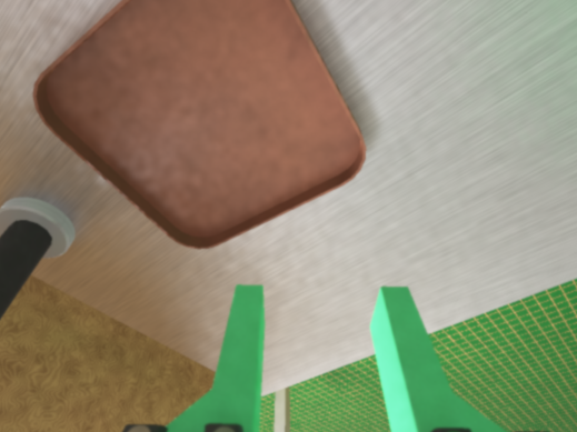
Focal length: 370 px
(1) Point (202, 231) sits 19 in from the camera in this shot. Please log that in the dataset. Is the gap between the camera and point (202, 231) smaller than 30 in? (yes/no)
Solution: Yes
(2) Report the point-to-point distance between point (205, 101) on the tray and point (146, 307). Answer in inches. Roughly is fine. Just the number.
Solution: 15
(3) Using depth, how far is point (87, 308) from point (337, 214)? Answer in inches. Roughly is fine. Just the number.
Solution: 22
